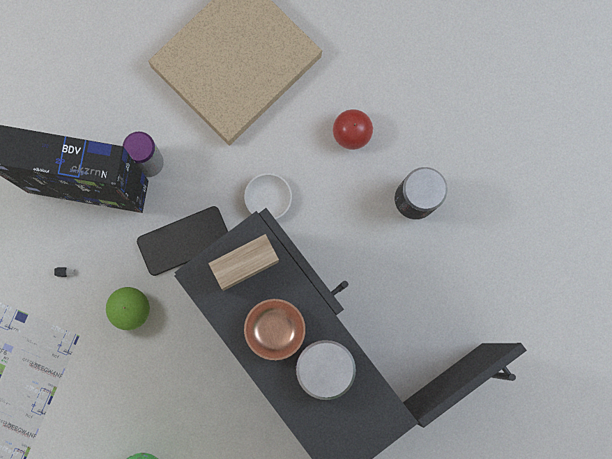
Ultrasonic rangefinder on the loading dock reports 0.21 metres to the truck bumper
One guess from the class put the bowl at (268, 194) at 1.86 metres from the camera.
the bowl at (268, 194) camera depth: 1.65 metres
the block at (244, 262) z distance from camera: 1.33 metres
